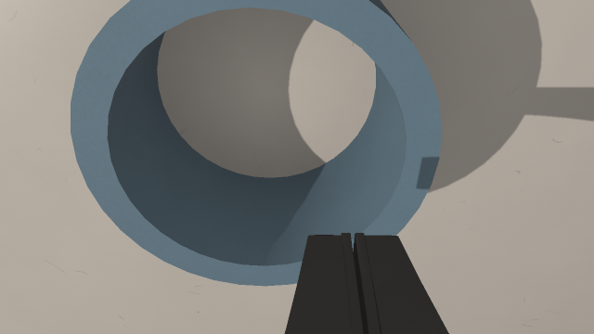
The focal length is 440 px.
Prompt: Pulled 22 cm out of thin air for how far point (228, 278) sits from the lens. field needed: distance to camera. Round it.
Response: 14 cm

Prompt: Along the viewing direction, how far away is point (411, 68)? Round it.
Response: 10 cm

